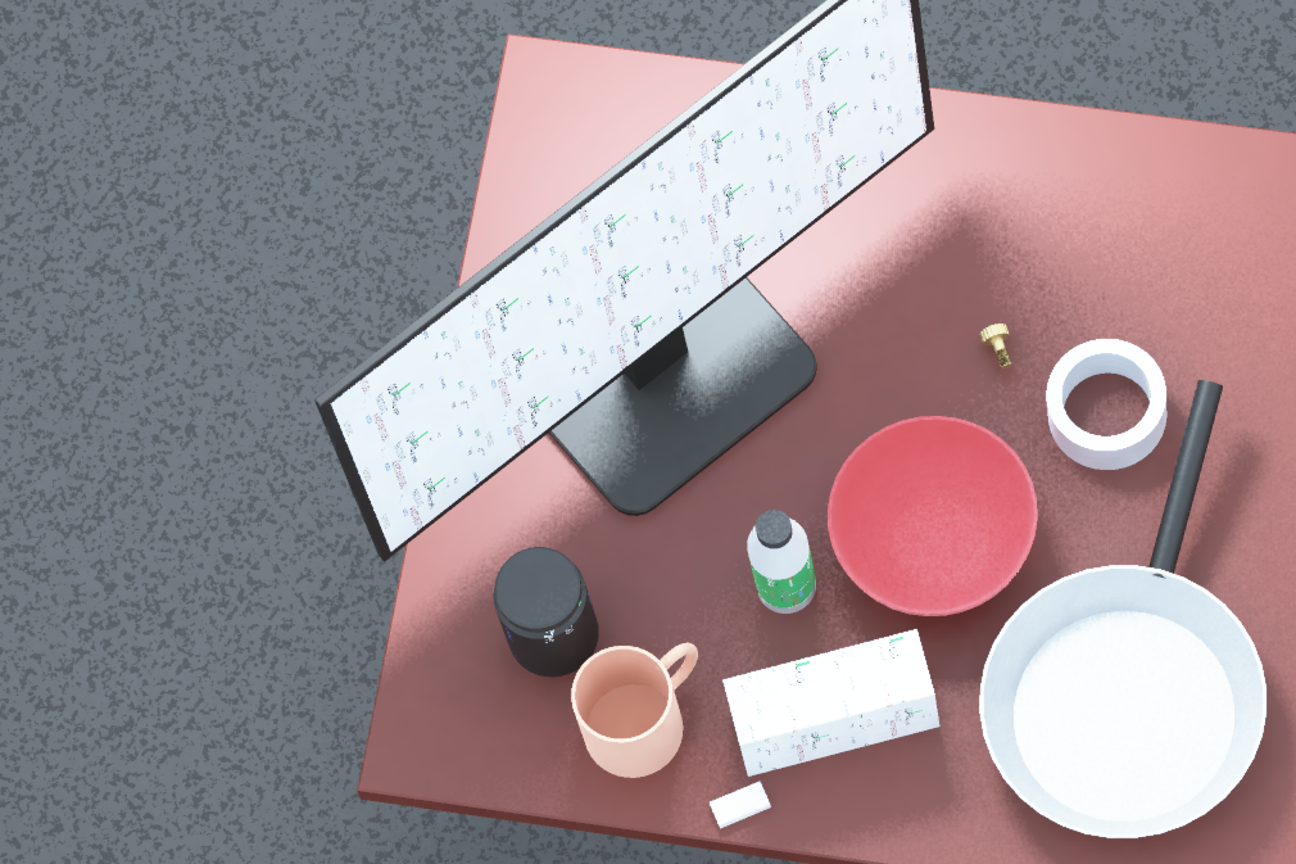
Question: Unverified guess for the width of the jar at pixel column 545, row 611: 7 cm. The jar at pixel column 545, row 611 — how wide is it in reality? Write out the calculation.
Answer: Distance from the camera ≈ 504.8 cm
Opposite edges: (502, 626), (590, 596)
Size in the image = √((590 - 502)² + (626 - 596)²) = 93 px
Focal length ≈ 6040 px
Physical size = distance from the camera · size in the image / focal length = 504.8 · 93 / 6040 = 7.8 cm
